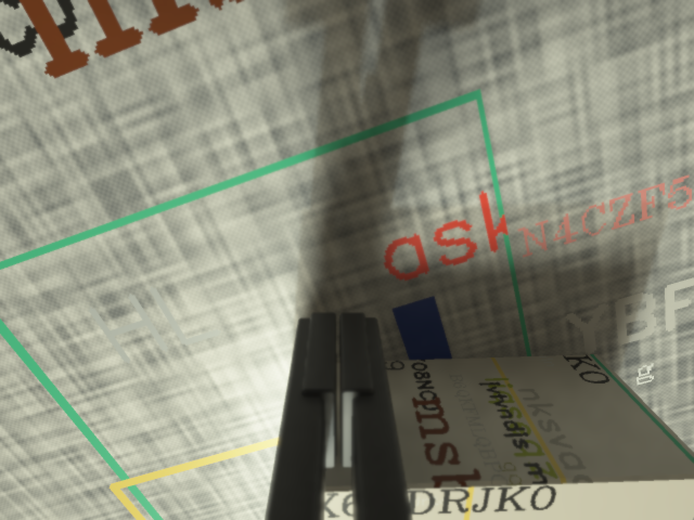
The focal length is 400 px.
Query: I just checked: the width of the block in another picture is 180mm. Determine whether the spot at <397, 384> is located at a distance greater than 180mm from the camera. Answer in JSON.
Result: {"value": false}
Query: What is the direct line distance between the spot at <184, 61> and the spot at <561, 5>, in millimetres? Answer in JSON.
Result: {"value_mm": 90}
